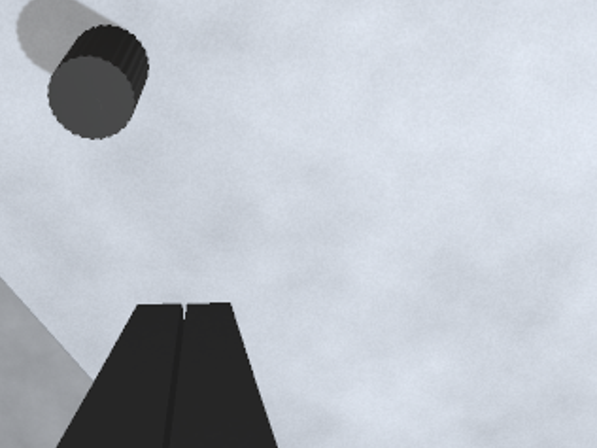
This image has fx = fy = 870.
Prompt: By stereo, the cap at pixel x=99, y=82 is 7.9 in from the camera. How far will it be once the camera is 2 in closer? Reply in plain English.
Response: Going by the figure you gave, it's 5.9 in.

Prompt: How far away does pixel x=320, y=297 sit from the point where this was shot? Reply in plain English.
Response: Depth: 10.3 in.

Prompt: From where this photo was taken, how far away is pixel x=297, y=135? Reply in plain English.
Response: That's 9.3 in.

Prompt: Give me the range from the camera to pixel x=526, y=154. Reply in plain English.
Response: The camera is 9.4 in from pixel x=526, y=154.

